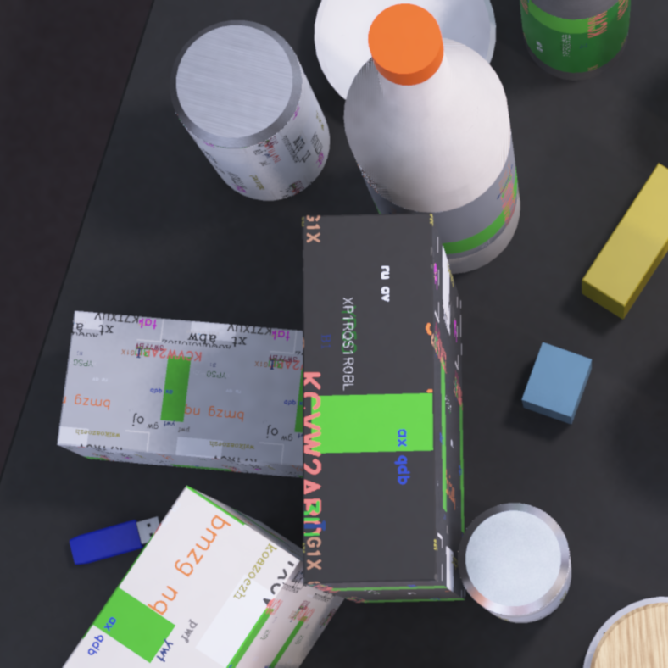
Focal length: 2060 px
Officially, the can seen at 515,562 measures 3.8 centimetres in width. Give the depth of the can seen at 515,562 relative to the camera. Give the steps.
Physical size ≈ 3.8 cm (your figure)
Edge pixels: (458, 563), (570, 563)
Size in the image = 570 - 458 = 112 px
Depth = focal length × physical size / size in the image = 2060 × 3.8 / 112 = 69.9 cm
